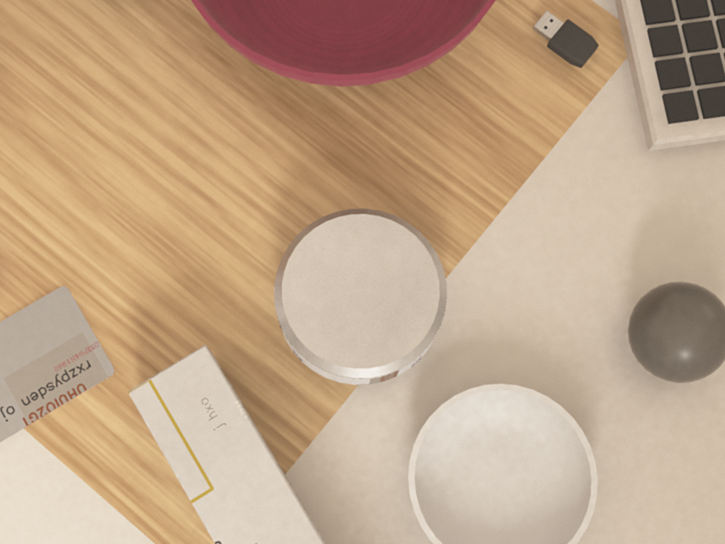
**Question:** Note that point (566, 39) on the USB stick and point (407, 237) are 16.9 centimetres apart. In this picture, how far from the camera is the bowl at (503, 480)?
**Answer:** 62.1 centimetres

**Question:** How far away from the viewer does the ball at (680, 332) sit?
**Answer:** 59 centimetres

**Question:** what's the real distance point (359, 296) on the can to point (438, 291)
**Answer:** 4.3 centimetres

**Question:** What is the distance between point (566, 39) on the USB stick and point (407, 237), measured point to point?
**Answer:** 16.9 centimetres

